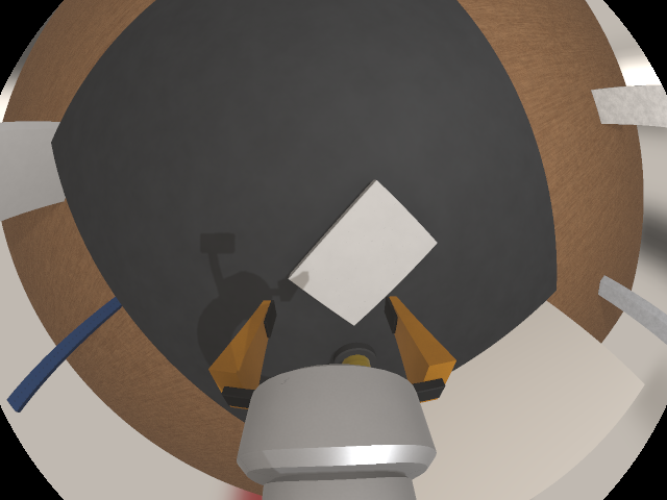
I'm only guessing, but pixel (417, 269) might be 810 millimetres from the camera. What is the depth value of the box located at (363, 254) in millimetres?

about 349 millimetres

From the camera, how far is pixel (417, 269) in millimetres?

about 385 millimetres

